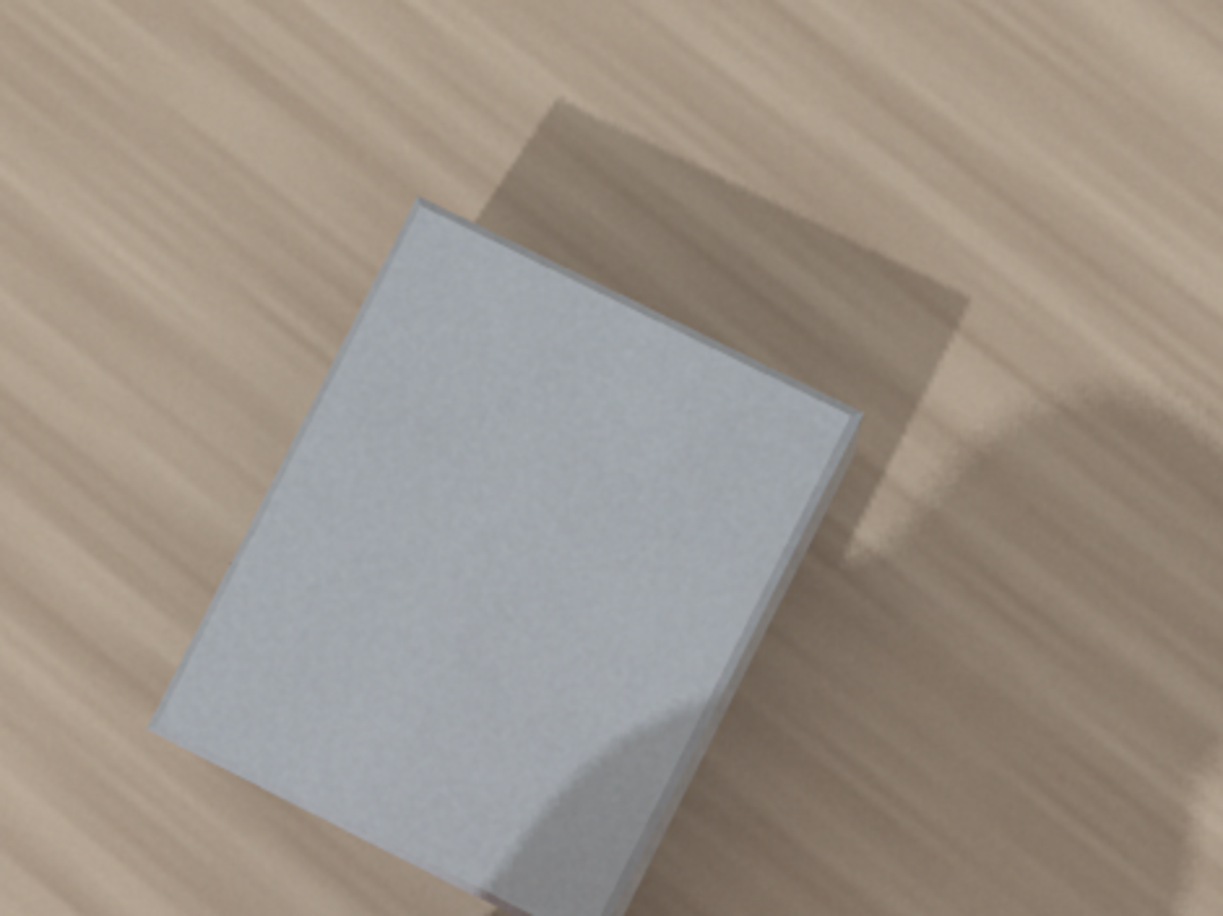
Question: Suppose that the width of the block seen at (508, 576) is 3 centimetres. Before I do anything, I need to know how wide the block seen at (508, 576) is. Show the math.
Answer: Real size = 3.0 cm (as stated)
There's nothing to calculate: the width is 3.0 cm.
